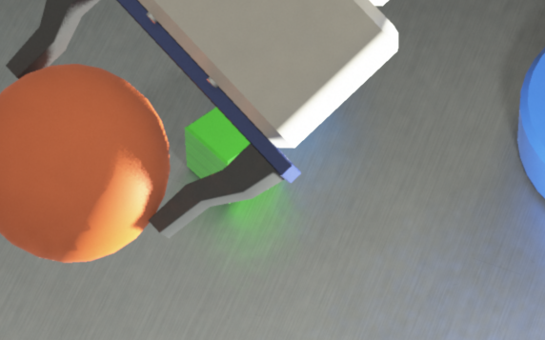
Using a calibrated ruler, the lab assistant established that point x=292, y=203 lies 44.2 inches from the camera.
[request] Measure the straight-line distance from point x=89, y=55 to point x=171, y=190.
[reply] approx. 3 inches
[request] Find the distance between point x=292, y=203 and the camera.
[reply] 44.2 inches
